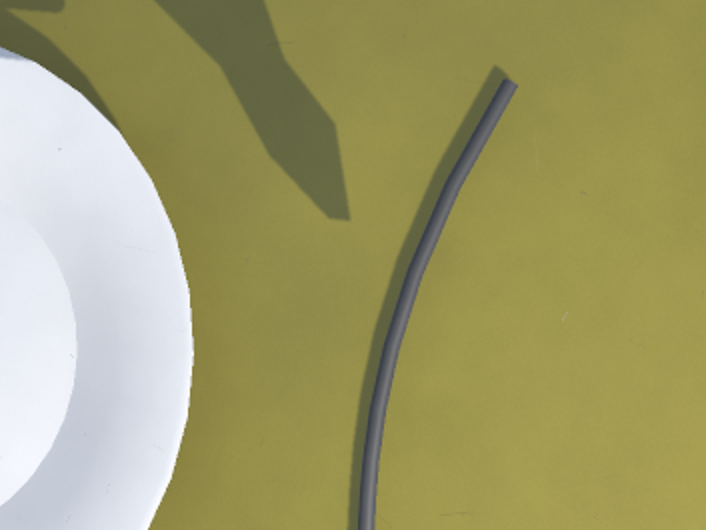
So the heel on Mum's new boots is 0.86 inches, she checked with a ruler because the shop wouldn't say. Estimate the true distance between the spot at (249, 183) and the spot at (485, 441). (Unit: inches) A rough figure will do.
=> ~5 inches
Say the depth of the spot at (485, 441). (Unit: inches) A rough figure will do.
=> ~10 inches
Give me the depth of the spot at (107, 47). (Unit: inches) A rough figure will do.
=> ~11 inches
